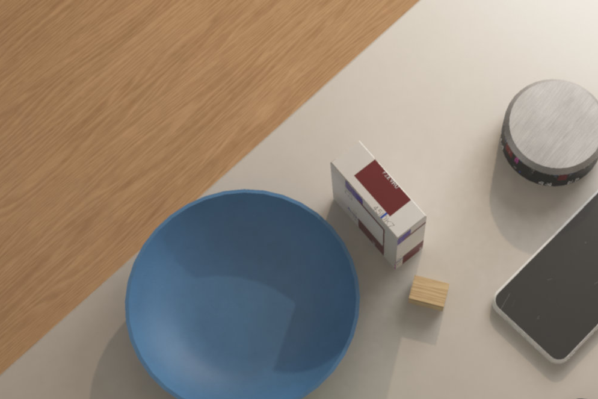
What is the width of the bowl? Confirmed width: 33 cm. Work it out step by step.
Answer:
Real size ≈ 33.0 cm (your figure)
Answer: 33.0 cm
